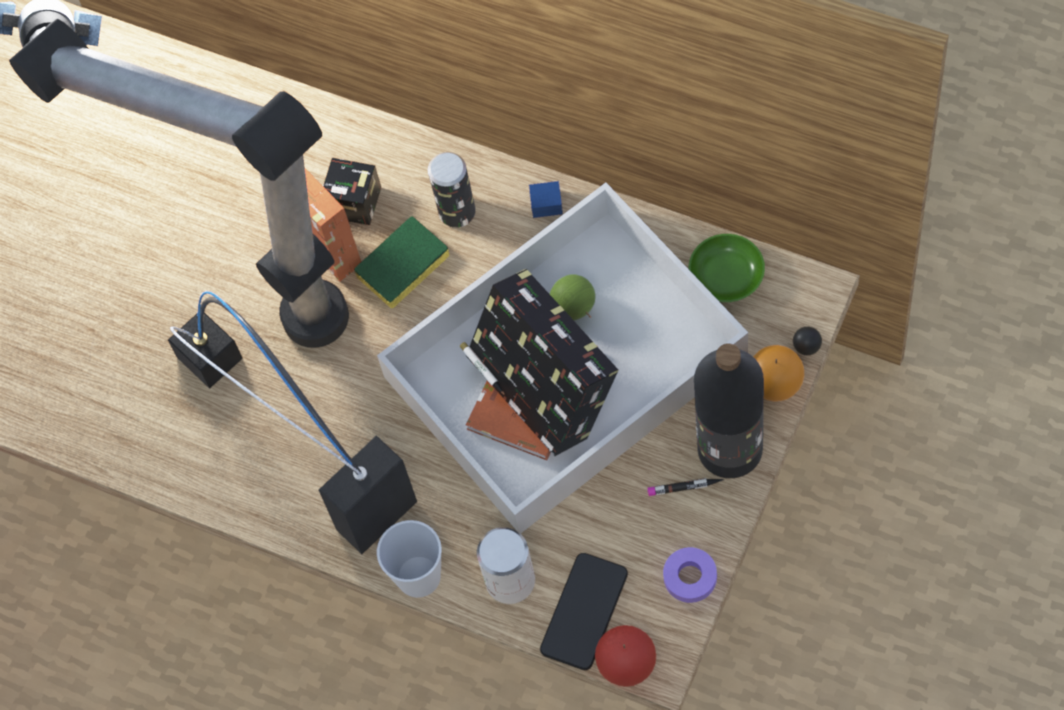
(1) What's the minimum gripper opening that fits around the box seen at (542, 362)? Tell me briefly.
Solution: I'd say 0.21 metres.
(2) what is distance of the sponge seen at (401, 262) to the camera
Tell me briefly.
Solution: It's about 3.46 metres away.
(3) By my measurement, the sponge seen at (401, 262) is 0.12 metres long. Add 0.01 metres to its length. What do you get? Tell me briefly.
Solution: Going by the figure you gave, it's 0.13 metres.
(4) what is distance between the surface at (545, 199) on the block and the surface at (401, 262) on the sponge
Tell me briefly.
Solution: I get 0.22 metres.
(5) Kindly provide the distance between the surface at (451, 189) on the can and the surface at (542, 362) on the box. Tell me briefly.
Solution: I get 0.3 metres.
